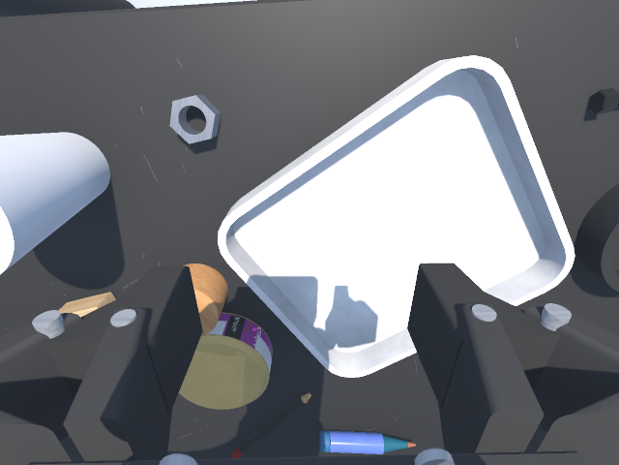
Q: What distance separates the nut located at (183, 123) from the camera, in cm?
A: 20 centimetres
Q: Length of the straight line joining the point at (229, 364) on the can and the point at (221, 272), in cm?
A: 7 centimetres
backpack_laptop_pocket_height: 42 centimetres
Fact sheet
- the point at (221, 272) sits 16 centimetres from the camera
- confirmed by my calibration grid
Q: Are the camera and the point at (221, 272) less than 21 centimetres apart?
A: Yes
